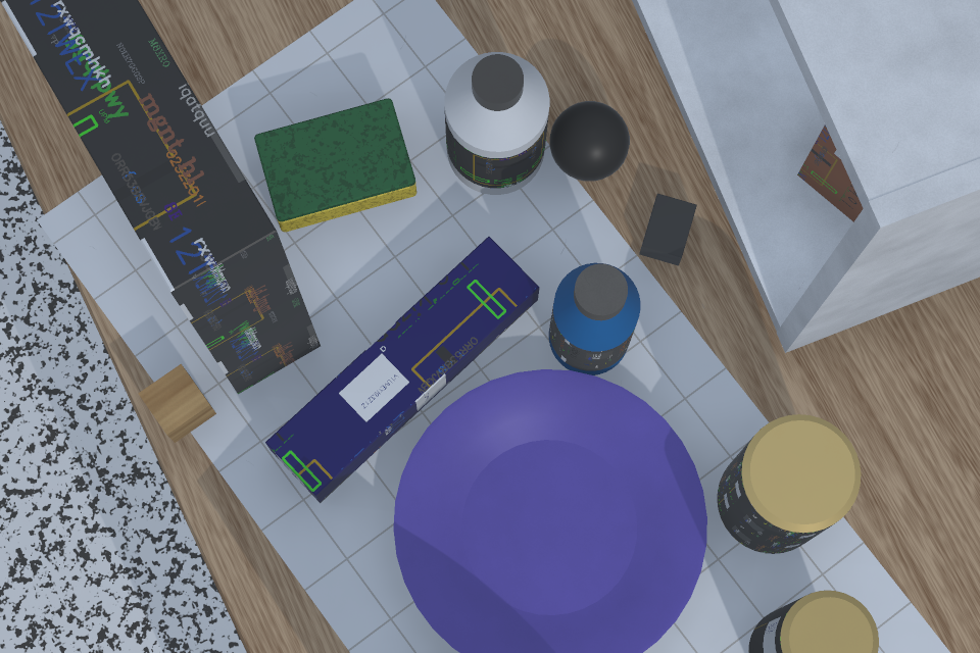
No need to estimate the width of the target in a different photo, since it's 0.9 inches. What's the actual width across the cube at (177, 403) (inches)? 1.2 inches
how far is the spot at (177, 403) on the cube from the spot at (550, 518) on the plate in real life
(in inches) 9.3 inches
